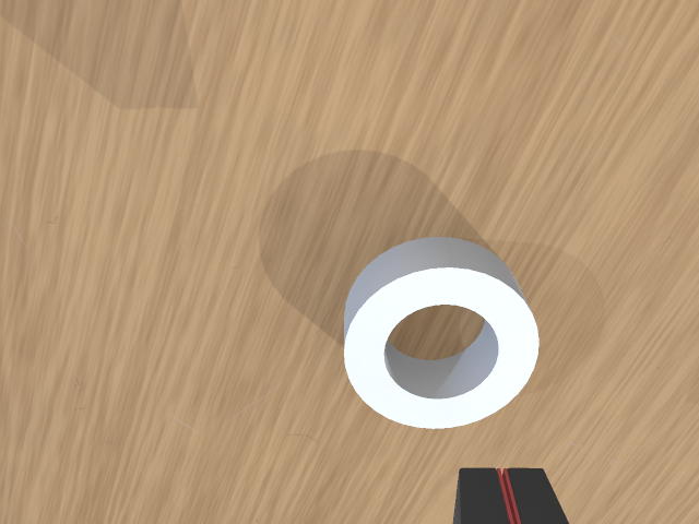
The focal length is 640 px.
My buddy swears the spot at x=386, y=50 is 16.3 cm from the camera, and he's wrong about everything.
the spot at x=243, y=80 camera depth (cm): 16.4
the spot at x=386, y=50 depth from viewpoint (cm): 16.1
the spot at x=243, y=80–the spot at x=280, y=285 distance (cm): 6
